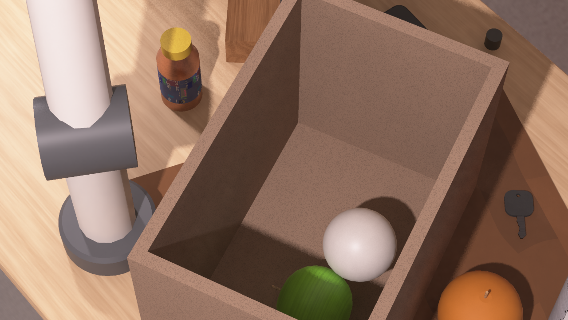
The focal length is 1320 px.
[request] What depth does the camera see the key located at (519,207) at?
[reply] Around 50.6 inches.
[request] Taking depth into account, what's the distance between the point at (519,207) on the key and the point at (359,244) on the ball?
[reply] Around 8.3 inches.
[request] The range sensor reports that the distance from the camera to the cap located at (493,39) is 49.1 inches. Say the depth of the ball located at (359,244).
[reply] Around 41.4 inches.
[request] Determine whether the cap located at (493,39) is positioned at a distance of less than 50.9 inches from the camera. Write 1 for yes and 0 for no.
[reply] 1
